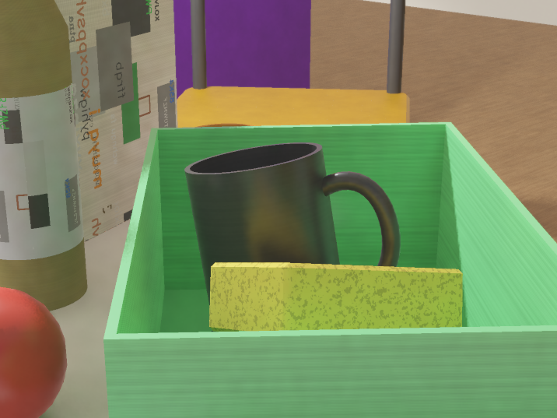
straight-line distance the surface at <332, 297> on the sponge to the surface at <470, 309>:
195 mm
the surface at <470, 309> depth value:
596 mm
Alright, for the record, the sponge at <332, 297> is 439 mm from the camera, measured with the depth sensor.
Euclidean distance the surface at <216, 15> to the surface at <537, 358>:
1987 mm
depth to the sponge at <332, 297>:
439 mm
